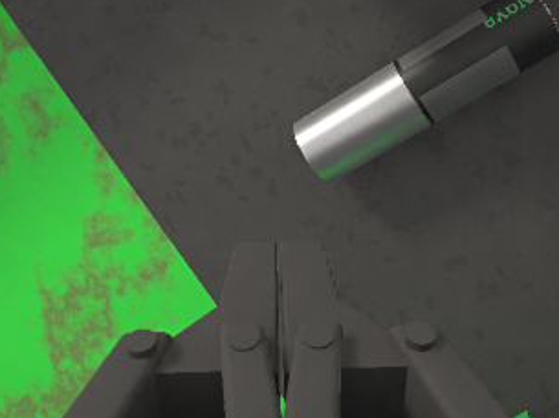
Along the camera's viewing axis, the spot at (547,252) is 16.6 centimetres out.
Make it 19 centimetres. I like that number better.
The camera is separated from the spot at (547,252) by 16.6 centimetres.
